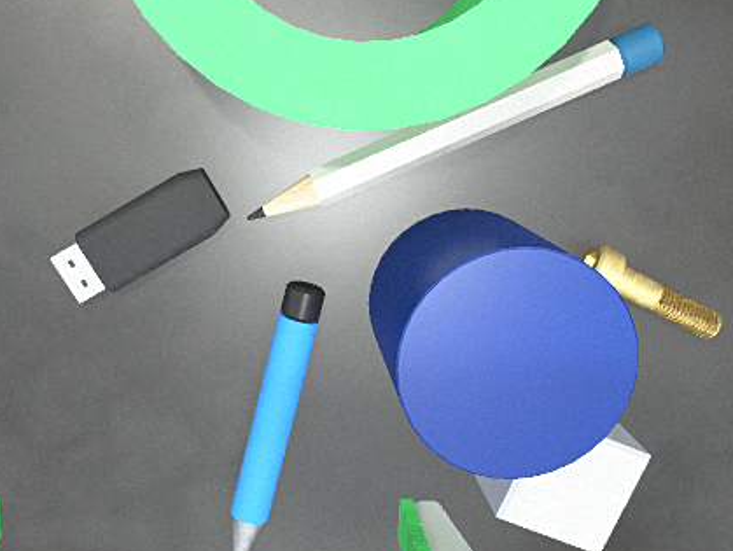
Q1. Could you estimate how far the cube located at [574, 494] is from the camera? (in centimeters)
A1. 22

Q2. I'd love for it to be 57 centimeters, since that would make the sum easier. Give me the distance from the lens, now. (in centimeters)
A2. 22

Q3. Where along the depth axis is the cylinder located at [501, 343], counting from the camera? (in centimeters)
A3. 18.1

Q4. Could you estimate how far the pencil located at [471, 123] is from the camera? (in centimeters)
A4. 21.6

